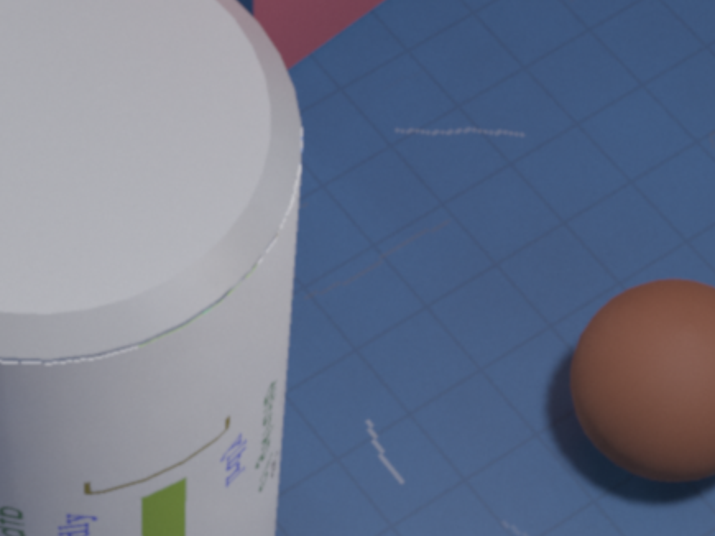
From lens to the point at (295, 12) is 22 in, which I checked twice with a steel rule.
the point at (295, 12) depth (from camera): 22 in
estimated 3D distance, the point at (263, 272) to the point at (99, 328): 1.1 in
